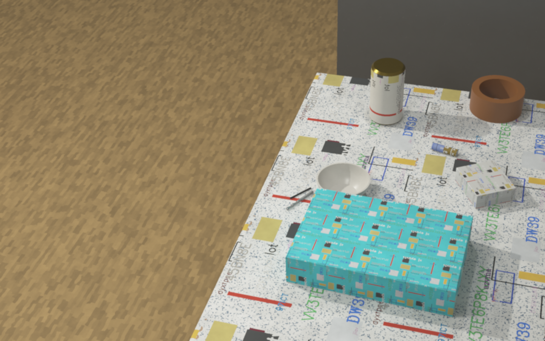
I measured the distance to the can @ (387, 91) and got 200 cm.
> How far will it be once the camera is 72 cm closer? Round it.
128 cm
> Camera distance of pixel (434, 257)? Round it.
161 cm
